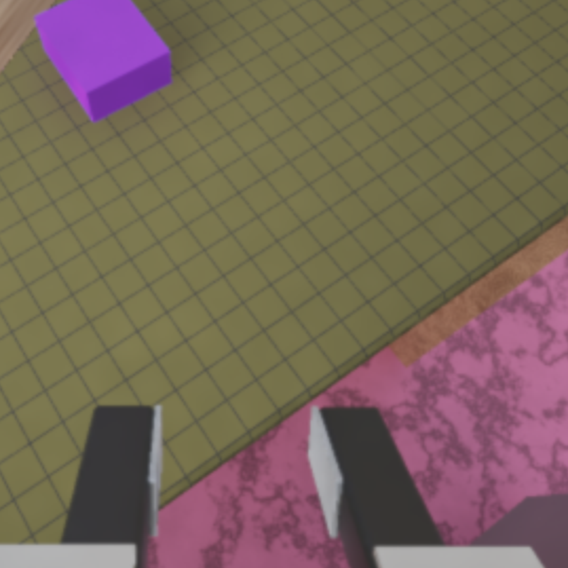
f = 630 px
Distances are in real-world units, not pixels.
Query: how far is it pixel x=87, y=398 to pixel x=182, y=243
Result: Roughly 2.1 inches in a straight line.
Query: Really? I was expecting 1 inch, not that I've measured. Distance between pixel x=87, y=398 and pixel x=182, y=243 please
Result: About 2.1 inches apart.
